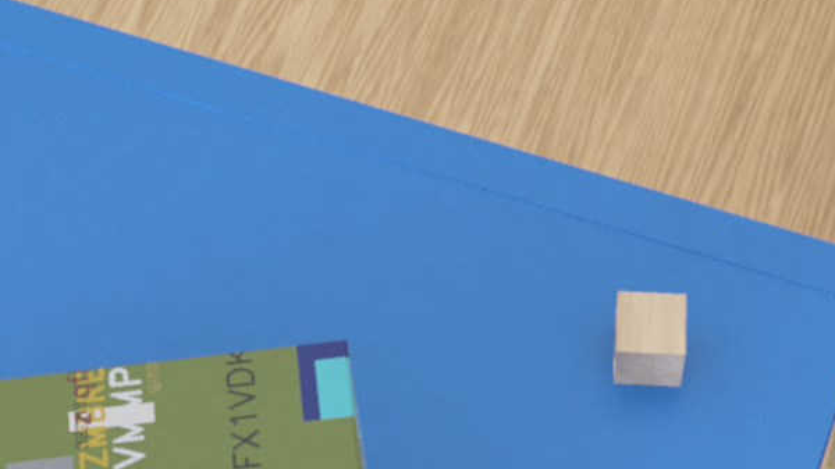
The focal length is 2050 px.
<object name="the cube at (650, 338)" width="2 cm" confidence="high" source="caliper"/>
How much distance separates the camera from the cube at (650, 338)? 59 cm
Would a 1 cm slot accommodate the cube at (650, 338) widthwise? nope
